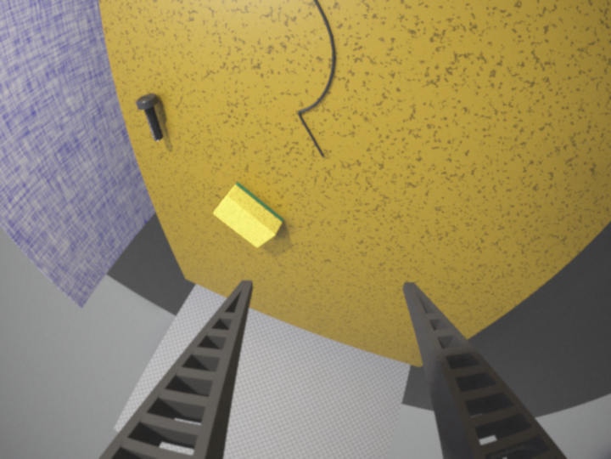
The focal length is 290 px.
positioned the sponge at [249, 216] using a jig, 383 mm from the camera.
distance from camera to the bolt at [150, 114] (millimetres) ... 324
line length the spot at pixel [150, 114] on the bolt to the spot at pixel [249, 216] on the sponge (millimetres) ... 194
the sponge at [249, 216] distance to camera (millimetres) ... 383
